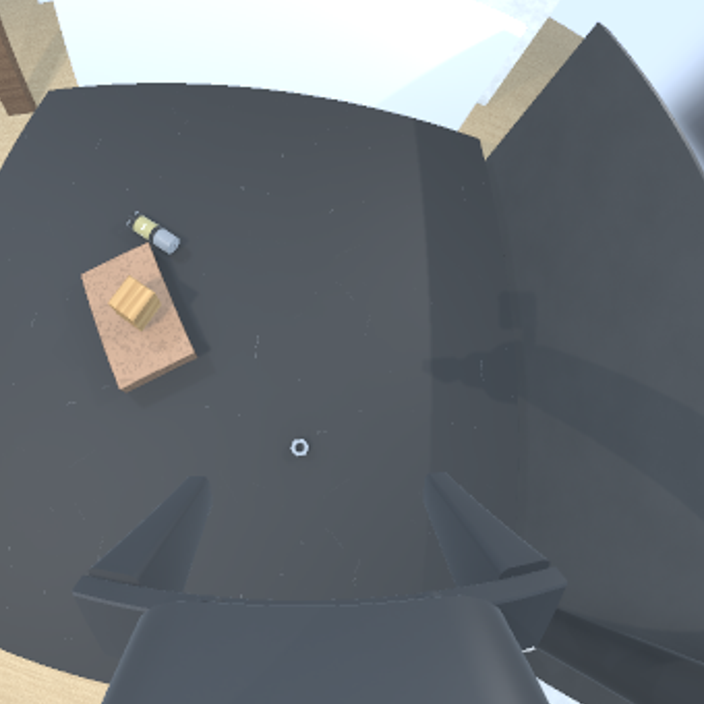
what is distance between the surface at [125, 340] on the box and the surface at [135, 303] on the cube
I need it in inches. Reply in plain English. Looks like 1.9 inches.
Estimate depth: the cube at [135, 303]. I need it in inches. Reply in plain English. 12.4 inches, roughly.
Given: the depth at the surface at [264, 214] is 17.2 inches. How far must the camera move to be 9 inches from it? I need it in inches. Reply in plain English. That comes to 8.2 inches.
